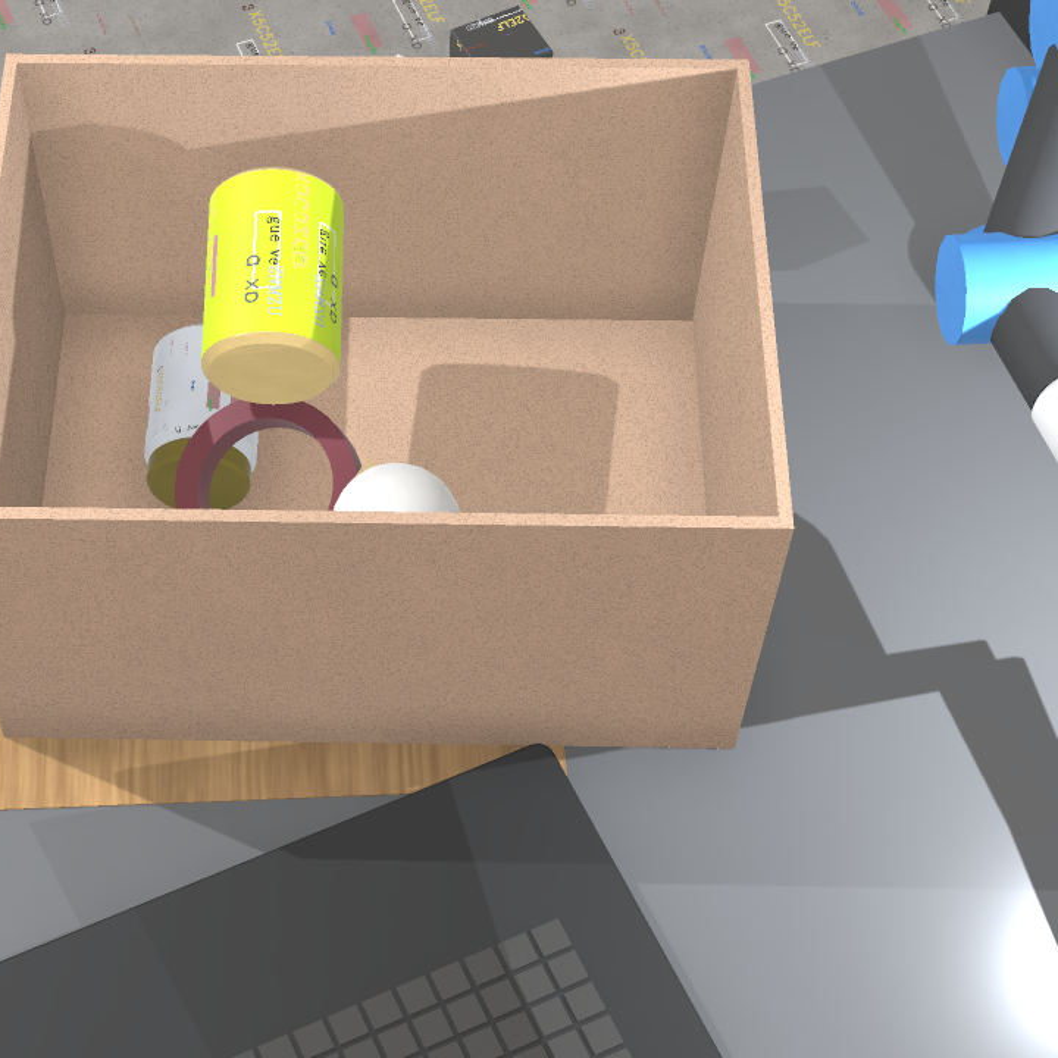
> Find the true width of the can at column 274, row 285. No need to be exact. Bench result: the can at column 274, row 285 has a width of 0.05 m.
0.05 m
